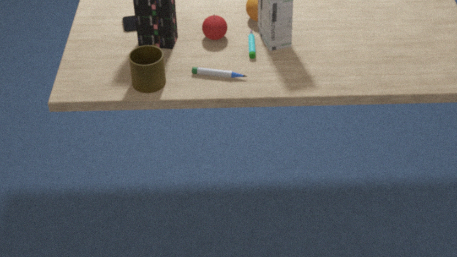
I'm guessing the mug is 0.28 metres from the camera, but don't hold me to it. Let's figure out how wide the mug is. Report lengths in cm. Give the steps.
Distance: about 166.3 cm
Edge pixels: (130, 71), (164, 66)
Span in pixels = sqrt((164 - 130)^2 + (71 - 66)^2) = 34 px
Focal length: about 710 px
Physical span = distance * span in pixels / focal length = 166.3 * 34 / 710 = 8.0 cm
